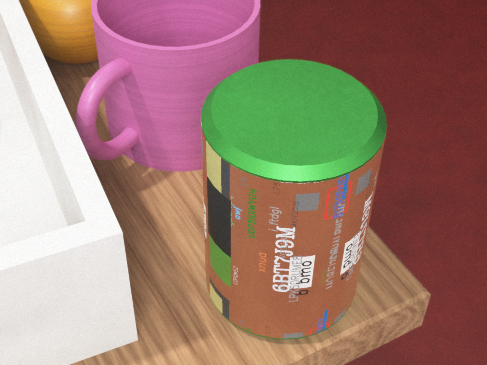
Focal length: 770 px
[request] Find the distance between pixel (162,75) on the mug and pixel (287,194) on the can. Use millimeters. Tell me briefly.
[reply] About 132 mm apart.
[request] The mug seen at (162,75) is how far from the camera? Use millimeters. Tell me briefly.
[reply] Maybe 389 mm.
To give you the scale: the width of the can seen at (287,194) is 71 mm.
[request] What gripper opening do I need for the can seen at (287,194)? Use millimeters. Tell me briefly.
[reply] No need to estimate: it's 71 mm.
